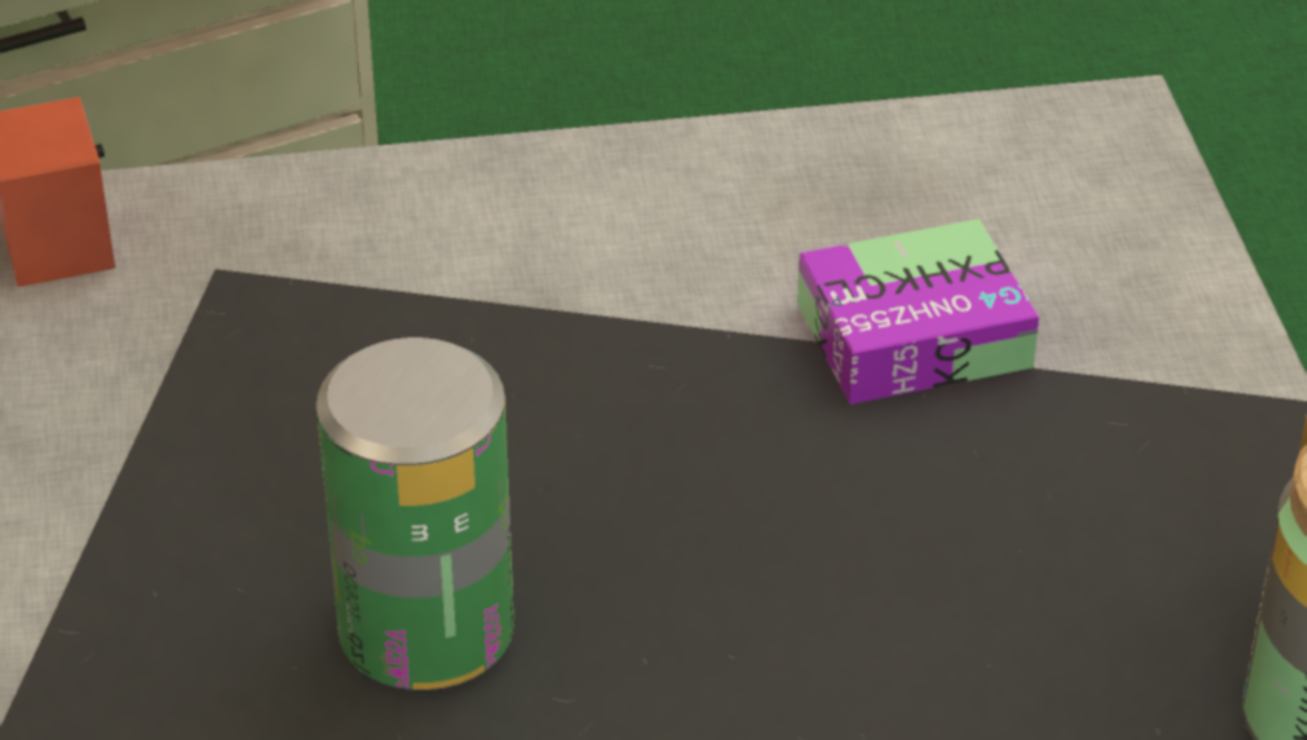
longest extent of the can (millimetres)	132
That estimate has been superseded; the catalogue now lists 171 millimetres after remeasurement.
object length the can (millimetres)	171
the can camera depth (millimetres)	1357
